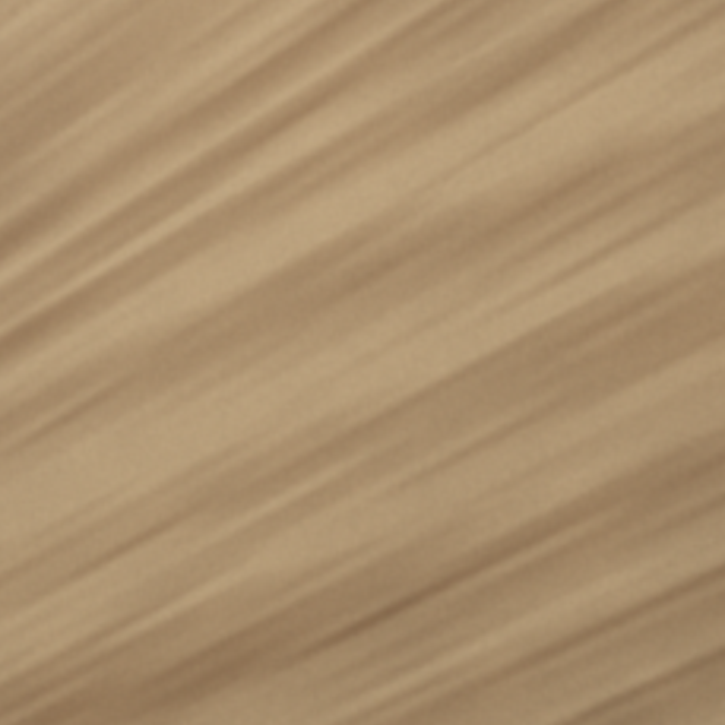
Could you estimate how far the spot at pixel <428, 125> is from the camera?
~14.9 cm
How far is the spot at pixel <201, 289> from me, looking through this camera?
~16.1 cm
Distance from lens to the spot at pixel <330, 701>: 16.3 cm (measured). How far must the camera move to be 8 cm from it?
8.3 cm
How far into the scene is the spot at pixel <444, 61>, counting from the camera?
~14.7 cm
